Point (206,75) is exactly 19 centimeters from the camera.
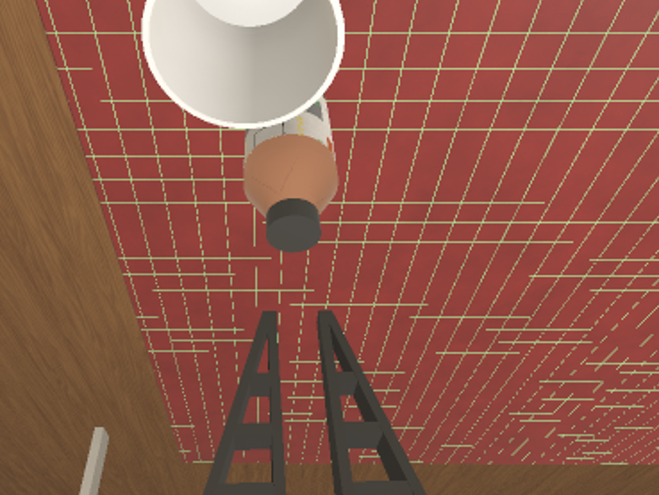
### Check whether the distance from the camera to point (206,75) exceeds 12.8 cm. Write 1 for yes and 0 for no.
1

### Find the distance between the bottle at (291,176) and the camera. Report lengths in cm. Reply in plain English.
The distance from the camera to the bottle at (291,176) is 20.6 cm.

